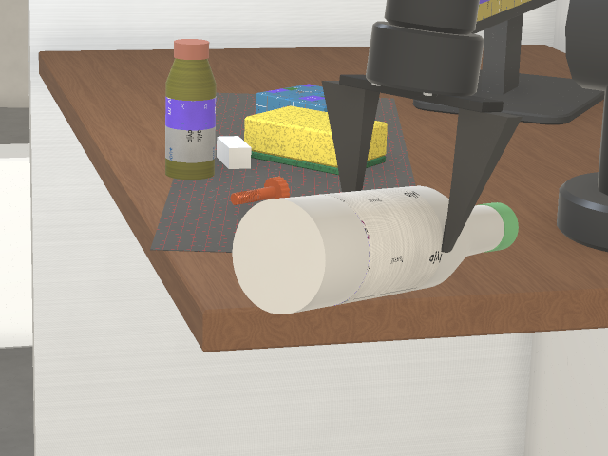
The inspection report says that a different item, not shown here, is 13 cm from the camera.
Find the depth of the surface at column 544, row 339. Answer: around 225.1 cm
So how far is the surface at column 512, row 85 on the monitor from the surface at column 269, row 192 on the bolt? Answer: around 55.7 cm
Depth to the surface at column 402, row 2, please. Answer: around 90.9 cm
